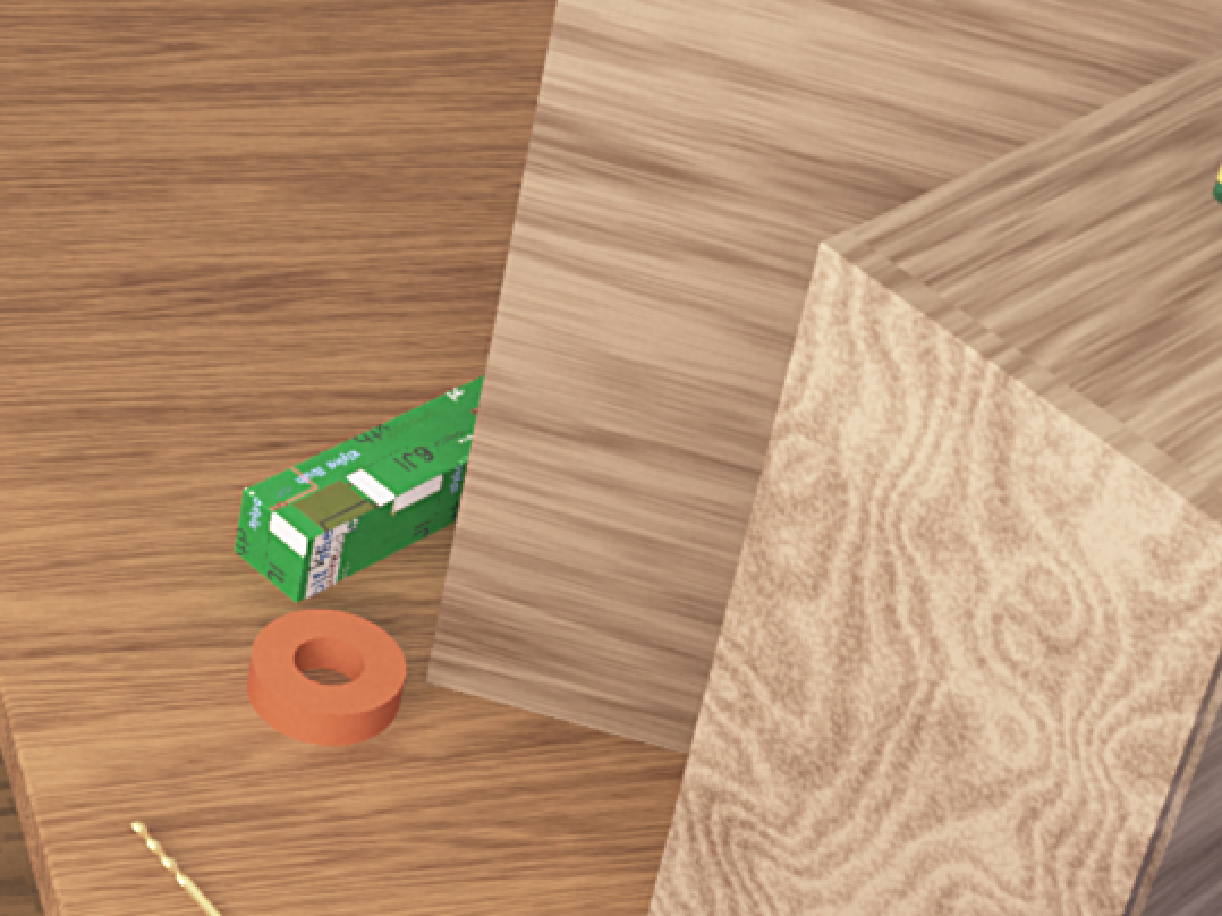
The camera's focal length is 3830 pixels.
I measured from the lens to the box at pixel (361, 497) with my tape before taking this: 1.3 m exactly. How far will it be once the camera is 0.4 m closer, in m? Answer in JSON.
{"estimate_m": 0.9}

